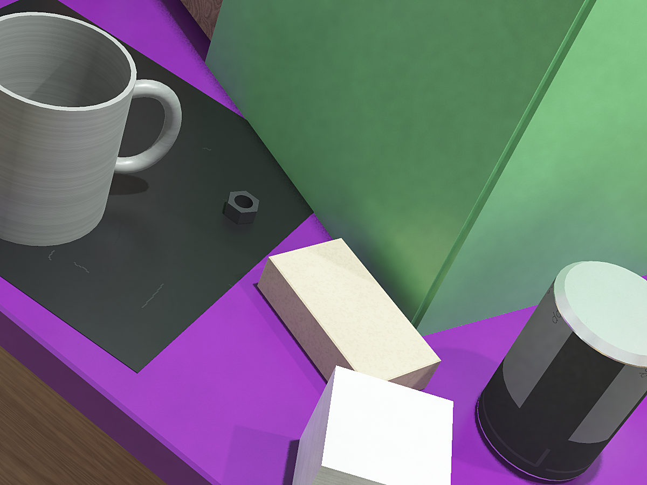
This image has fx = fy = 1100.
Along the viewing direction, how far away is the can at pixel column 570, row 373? approximately 56.4 cm
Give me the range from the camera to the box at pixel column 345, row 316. approximately 62.6 cm
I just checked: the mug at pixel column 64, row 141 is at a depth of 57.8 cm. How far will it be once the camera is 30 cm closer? 27.8 cm
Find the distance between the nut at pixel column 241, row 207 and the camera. approximately 70.6 cm
